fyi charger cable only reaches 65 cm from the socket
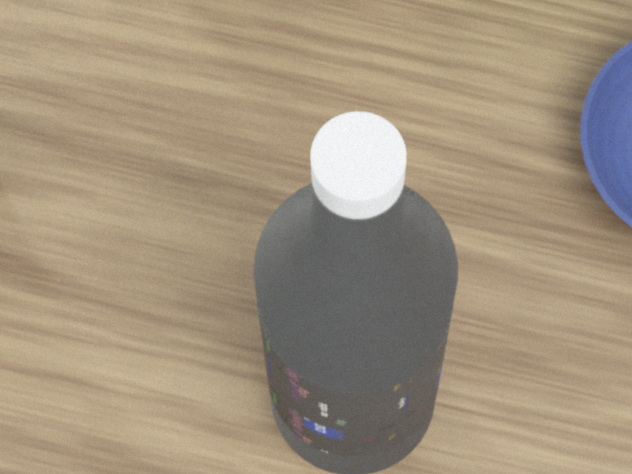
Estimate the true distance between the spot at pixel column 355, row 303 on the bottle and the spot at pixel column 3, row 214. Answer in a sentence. I'd say 29.6 cm.
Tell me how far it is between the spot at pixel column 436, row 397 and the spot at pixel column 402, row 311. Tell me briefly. About 21.1 cm, straight-line.
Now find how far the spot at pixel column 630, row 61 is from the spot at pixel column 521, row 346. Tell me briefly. Looks like 14.7 cm.
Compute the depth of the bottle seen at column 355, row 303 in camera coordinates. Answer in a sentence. It's roughly 68.2 cm from the lens.
